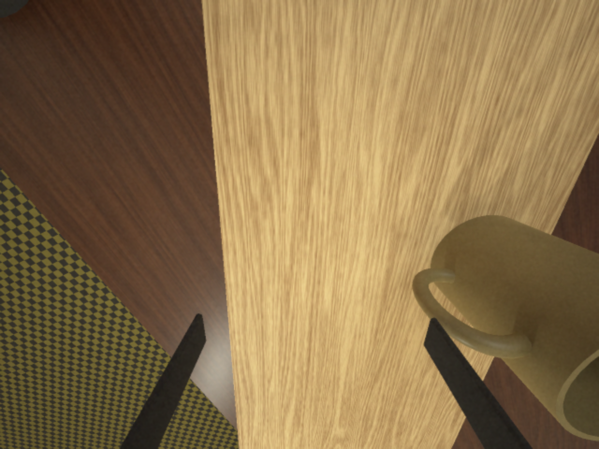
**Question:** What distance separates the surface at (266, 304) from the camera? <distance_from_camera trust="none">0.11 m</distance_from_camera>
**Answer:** The z-distance from the camera to the surface at (266, 304) is 0.21 m.

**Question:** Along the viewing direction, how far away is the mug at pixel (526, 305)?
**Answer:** The scene depth at the mug at pixel (526, 305) is 0.118 m.

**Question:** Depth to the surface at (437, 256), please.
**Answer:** Measured from the camera, the surface at (437, 256) is 0.187 m away.

